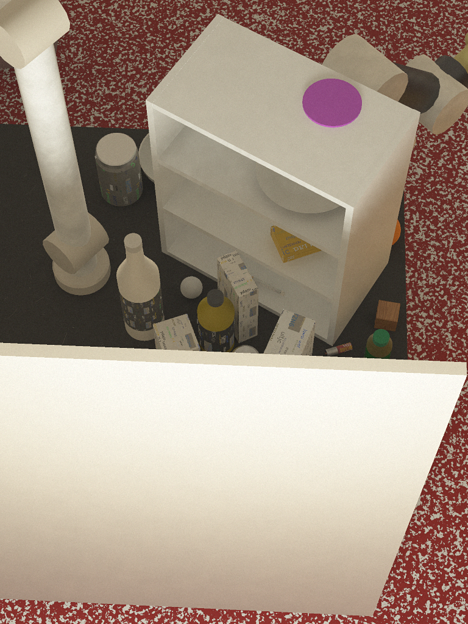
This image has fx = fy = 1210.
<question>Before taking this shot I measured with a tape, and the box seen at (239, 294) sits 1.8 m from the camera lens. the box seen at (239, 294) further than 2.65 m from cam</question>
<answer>No</answer>
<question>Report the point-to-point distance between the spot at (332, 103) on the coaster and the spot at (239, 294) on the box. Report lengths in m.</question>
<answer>0.32 m</answer>
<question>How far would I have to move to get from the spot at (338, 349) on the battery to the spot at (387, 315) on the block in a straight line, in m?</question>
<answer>0.09 m</answer>
